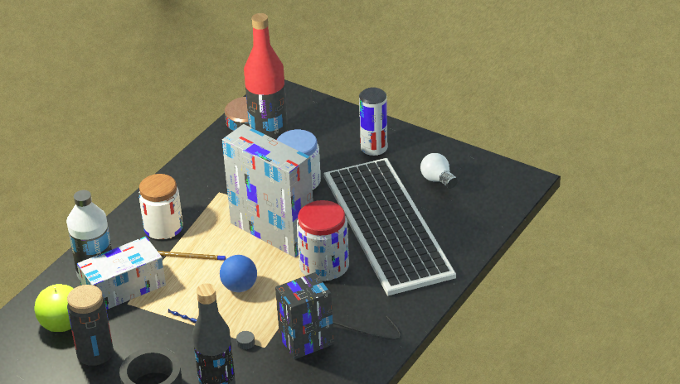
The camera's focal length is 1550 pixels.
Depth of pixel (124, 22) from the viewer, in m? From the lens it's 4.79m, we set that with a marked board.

4.79m.

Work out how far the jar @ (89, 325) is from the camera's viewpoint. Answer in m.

~2.56m.

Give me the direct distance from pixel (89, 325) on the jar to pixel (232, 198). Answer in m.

~0.42m.

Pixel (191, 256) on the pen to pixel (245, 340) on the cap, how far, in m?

~0.25m.

